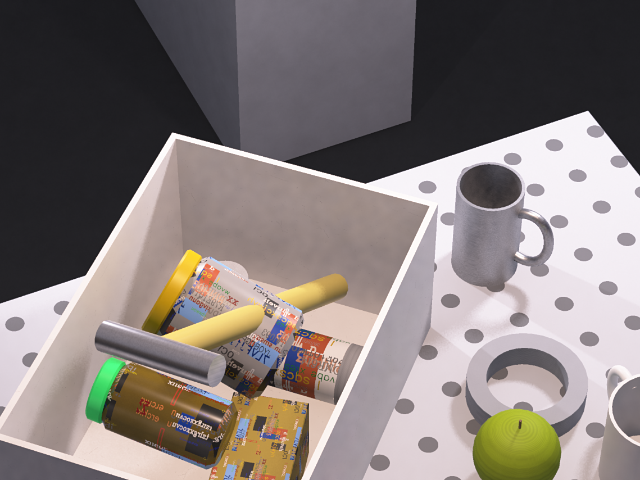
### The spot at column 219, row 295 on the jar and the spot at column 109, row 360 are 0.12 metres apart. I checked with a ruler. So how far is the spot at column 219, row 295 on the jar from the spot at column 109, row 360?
0.12 metres, going by the figure you gave.

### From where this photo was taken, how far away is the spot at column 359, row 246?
It's 2.18 metres away.

